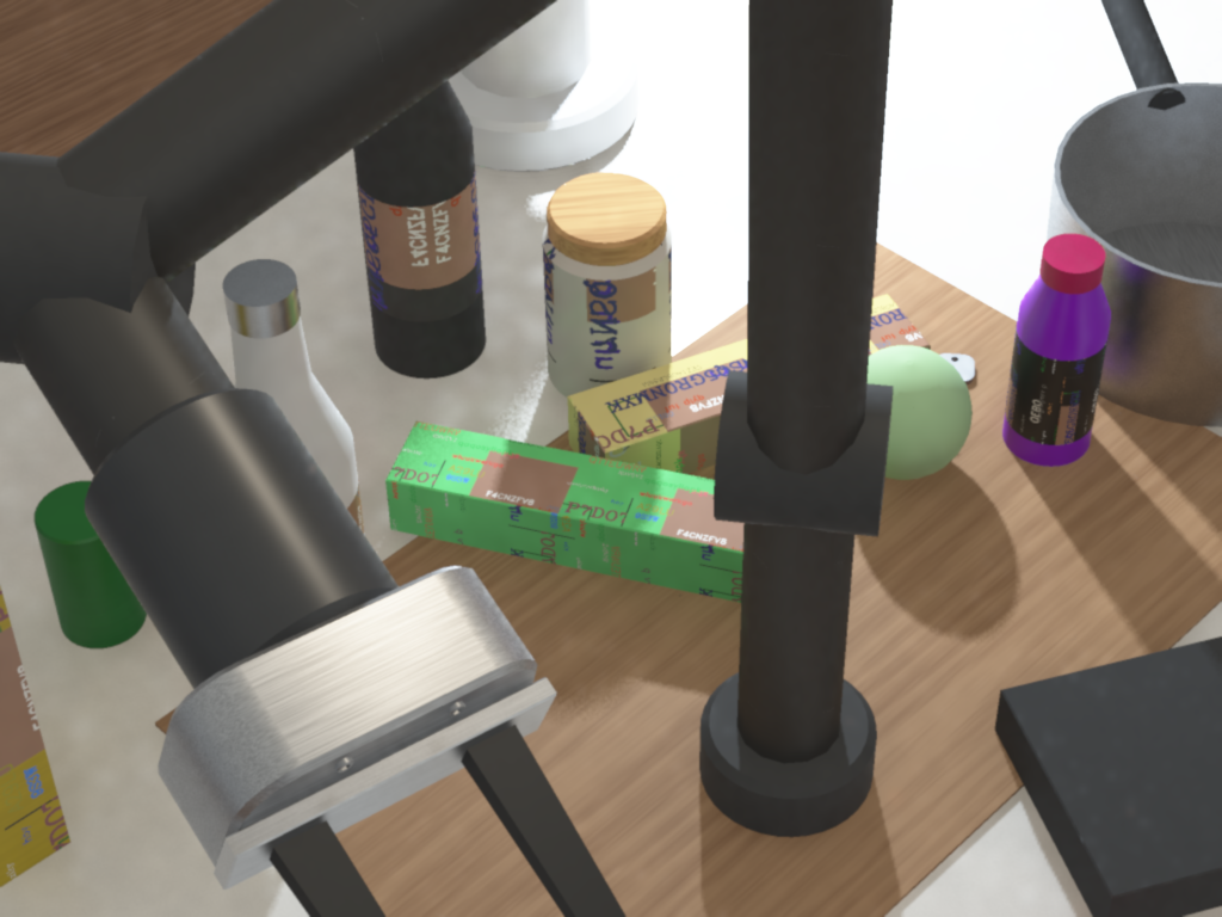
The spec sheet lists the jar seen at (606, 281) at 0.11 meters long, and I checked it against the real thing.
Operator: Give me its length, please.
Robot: According to the information above, 0.11 meters.
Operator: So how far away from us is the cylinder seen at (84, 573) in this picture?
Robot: 1.179 meters.
